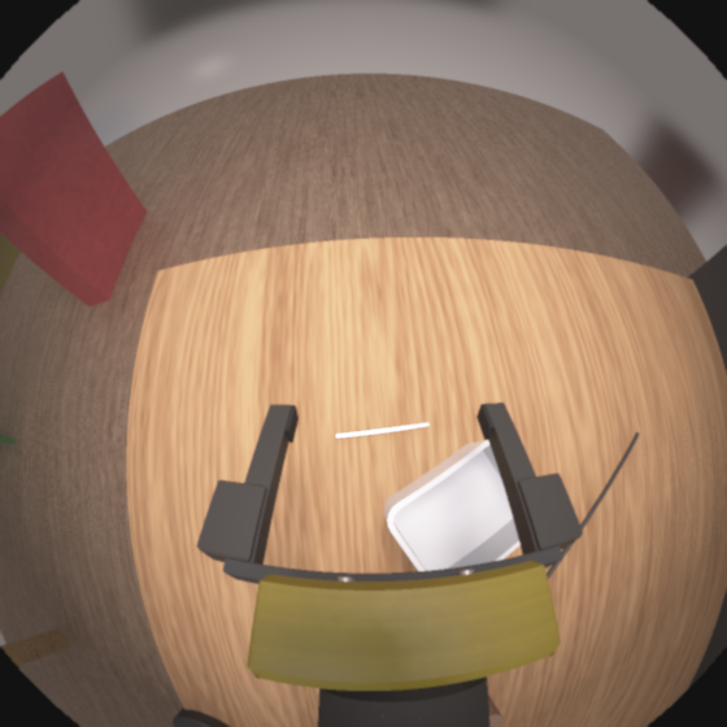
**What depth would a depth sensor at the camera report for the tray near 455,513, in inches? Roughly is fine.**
7

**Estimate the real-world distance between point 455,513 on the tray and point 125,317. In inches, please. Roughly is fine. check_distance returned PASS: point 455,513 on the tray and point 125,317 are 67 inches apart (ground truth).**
67

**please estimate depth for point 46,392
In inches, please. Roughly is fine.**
39

